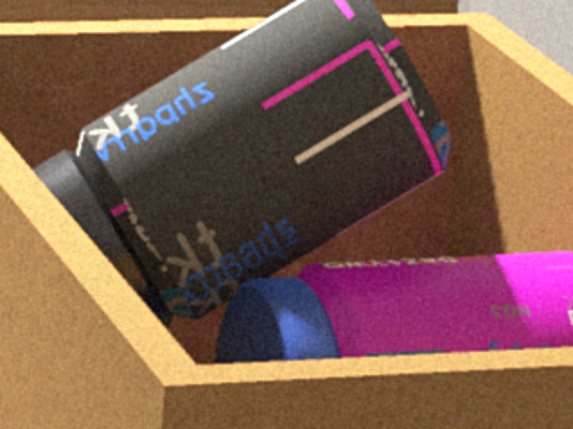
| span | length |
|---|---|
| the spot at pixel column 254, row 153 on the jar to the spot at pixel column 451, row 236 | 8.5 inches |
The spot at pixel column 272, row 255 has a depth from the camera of 49.6 inches.
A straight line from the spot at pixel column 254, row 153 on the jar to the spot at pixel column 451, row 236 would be 8.5 inches long.
